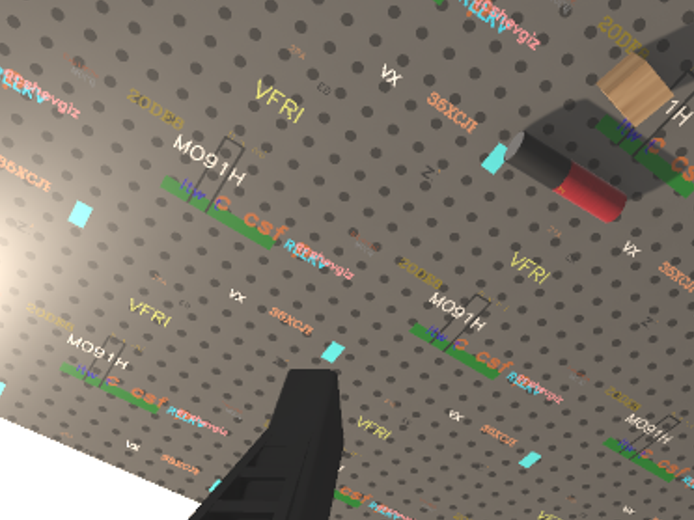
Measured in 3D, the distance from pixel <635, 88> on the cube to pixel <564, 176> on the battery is 5 cm.
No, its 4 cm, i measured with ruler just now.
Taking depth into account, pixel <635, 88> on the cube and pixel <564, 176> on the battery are 4 cm apart.
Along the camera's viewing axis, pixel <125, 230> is 26 cm out.
